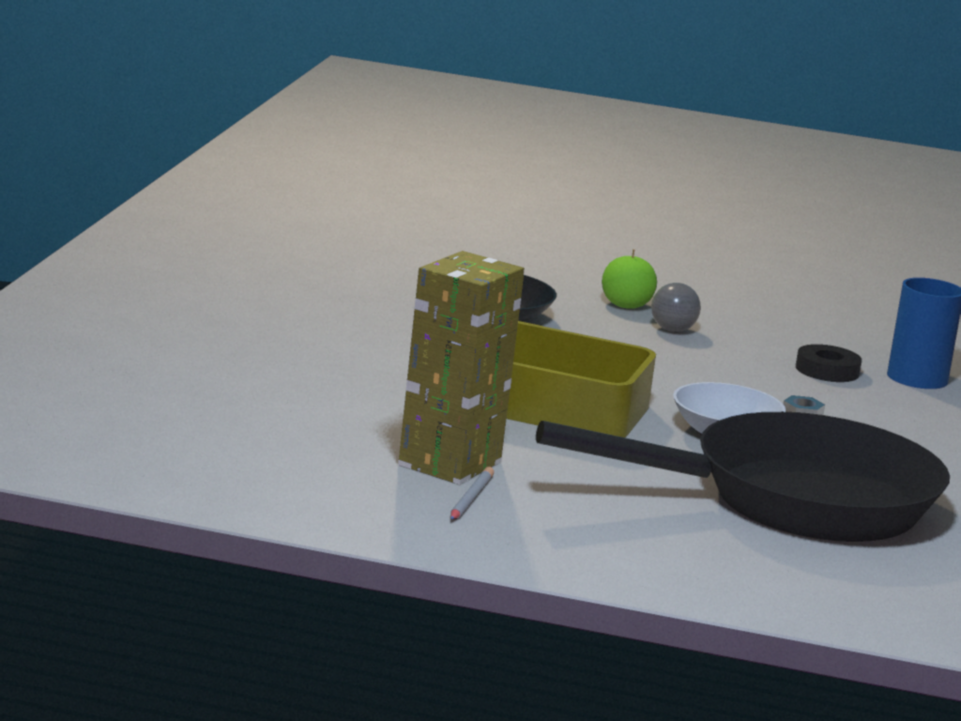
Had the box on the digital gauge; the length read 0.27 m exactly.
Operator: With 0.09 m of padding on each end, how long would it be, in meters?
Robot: 0.45 m
